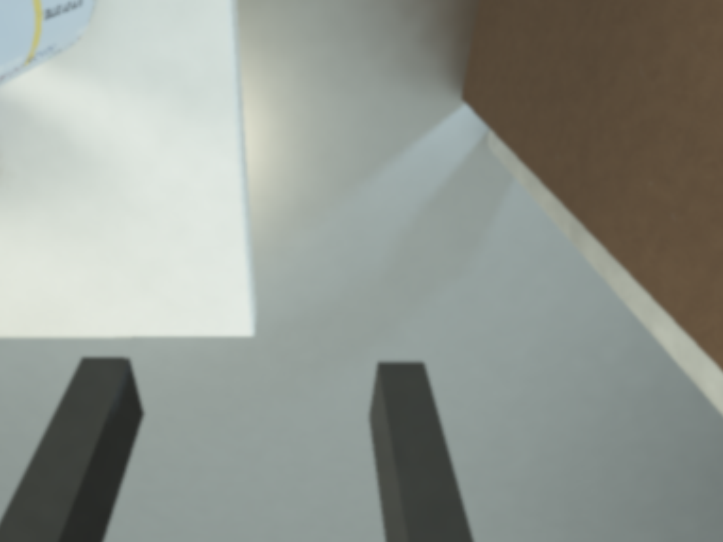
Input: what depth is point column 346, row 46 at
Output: 83 cm
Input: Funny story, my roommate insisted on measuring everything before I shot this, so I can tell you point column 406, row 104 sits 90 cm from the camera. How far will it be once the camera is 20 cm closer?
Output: 70 cm
